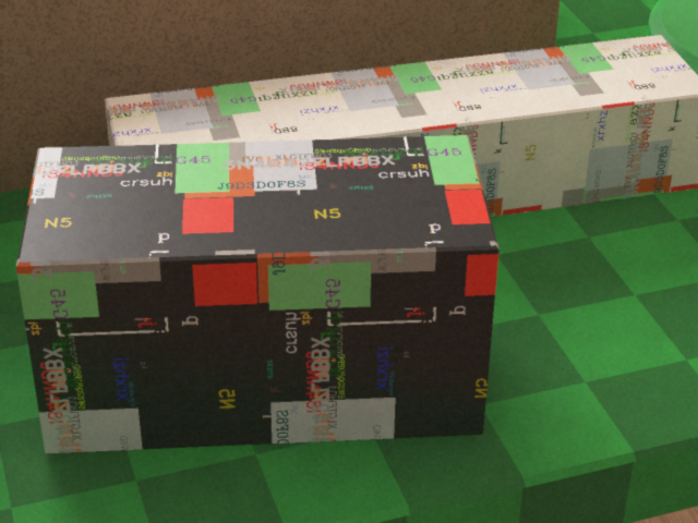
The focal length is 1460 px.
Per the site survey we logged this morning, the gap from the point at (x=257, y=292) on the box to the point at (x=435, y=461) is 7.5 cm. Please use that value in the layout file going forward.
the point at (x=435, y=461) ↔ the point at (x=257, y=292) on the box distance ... 7.5 cm
